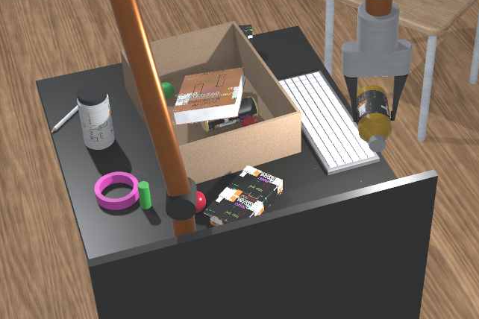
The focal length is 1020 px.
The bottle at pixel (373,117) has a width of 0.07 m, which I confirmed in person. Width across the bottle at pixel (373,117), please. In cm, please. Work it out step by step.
Real span ≈ 7.0 cm (from the question)
So the width is 7.0 cm.
